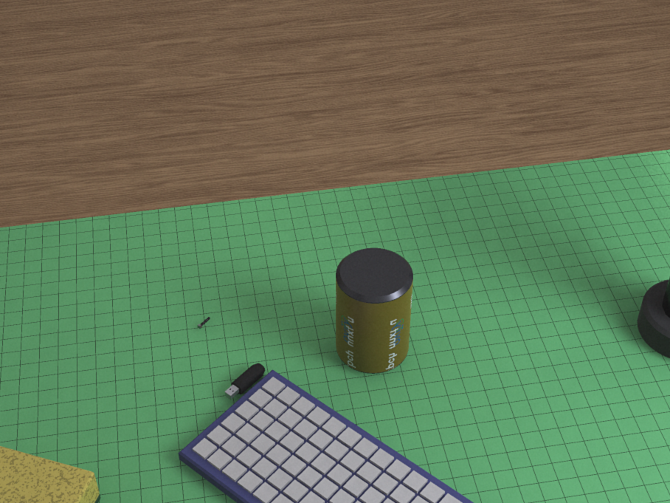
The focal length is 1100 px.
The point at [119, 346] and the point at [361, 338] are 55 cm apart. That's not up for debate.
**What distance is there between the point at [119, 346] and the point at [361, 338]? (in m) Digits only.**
0.55

